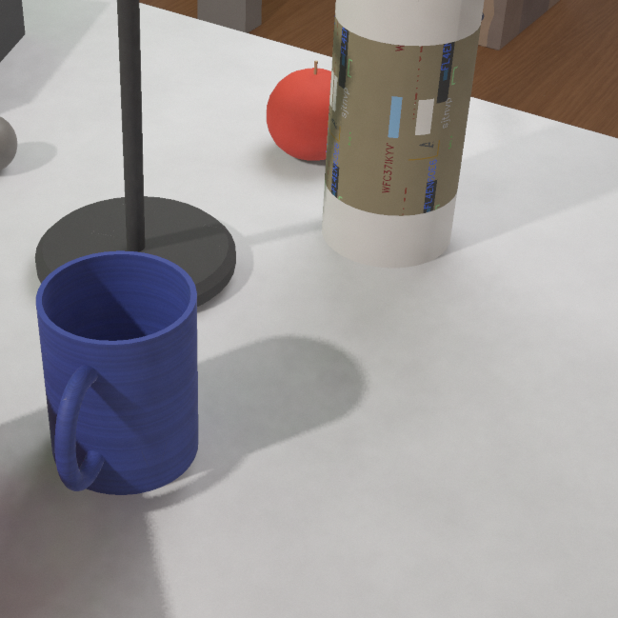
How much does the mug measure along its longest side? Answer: 13 cm.
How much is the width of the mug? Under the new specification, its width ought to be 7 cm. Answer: 8 cm.
